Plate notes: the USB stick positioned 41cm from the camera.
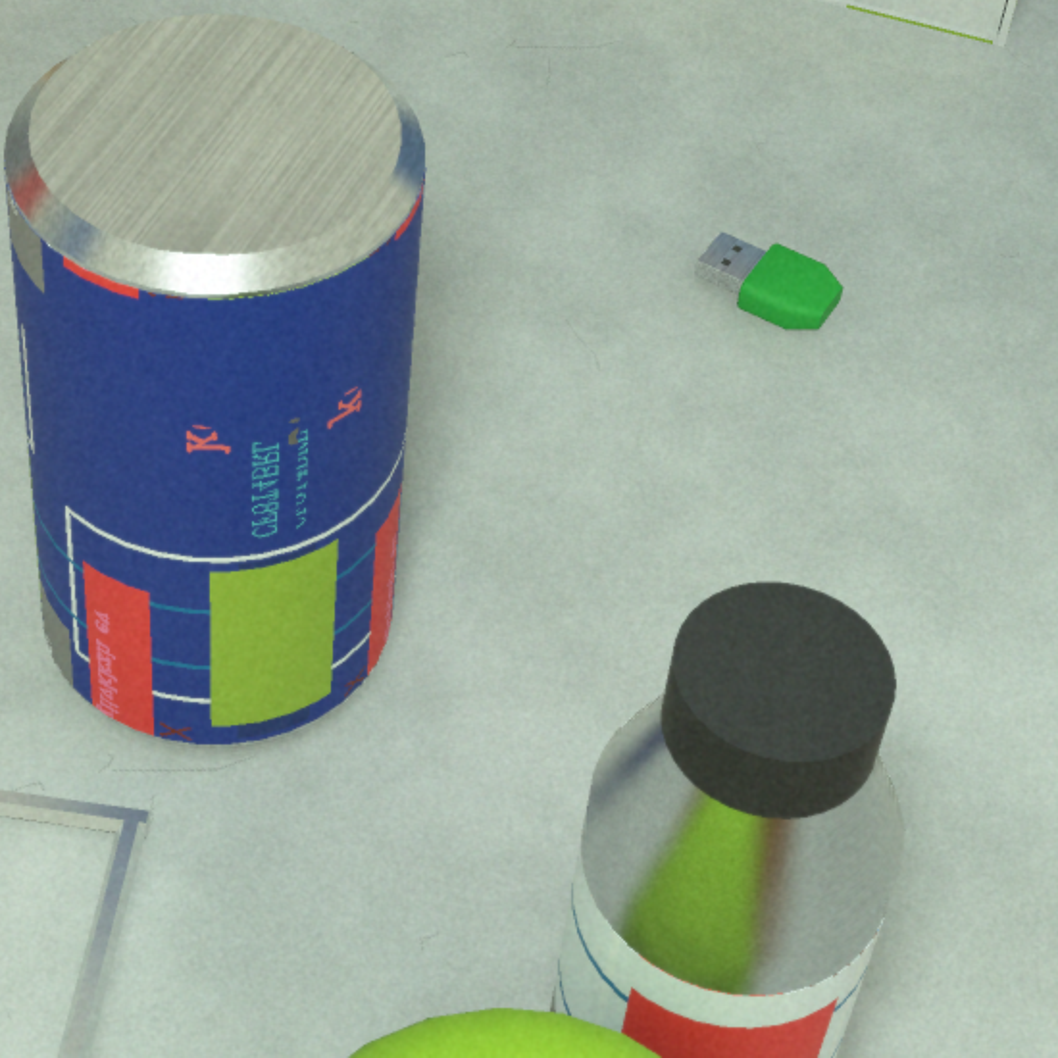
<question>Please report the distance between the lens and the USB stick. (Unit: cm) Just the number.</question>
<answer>41</answer>
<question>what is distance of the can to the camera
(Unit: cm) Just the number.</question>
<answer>29</answer>
